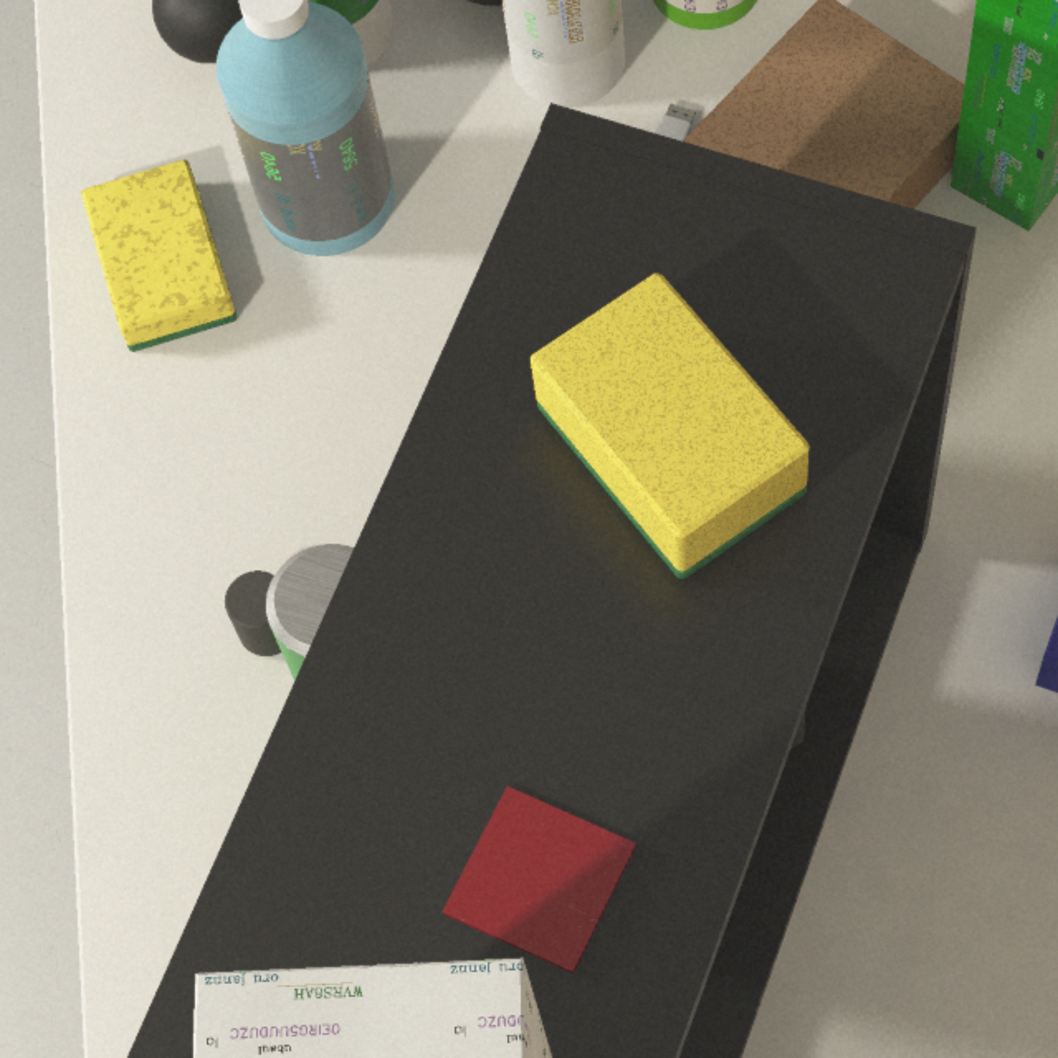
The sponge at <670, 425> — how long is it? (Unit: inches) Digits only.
3.8
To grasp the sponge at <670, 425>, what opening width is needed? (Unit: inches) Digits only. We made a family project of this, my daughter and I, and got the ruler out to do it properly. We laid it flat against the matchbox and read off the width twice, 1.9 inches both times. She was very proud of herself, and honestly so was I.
2.6
